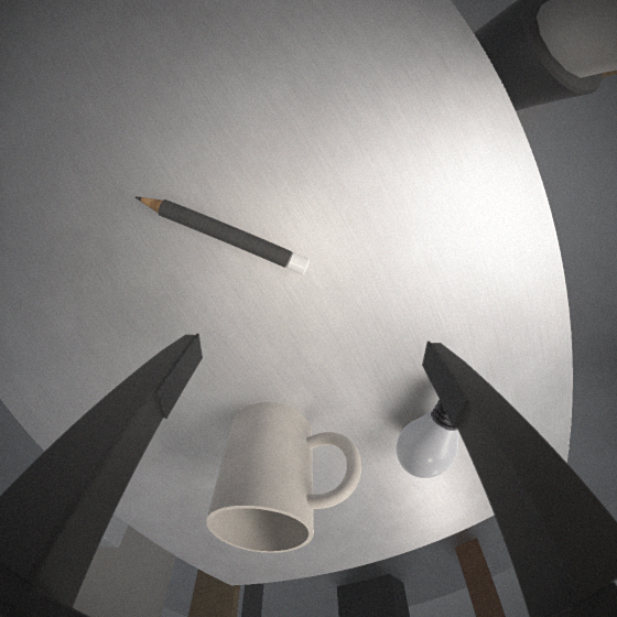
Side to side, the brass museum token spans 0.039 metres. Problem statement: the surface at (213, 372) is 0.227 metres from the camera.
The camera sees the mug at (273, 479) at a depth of 0.168 metres.
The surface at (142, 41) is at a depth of 0.135 metres.
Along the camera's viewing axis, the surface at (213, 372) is 0.227 metres out.
